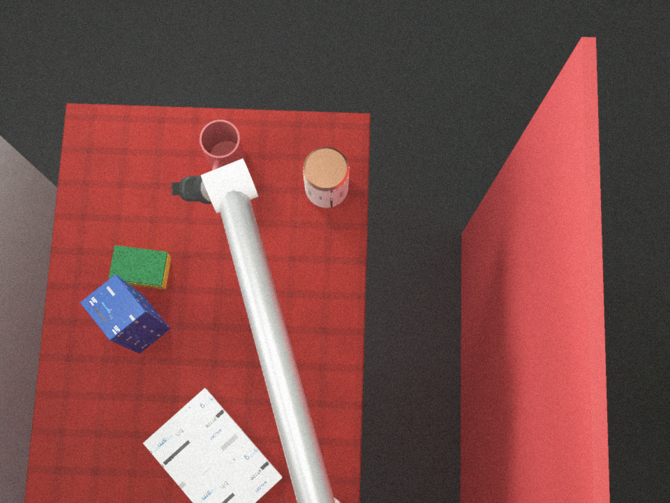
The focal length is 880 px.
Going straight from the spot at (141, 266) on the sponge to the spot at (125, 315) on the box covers 0.6 feet.
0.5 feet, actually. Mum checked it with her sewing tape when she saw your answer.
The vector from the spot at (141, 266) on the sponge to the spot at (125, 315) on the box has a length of 0.5 feet.
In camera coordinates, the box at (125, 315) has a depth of 3.3 feet.
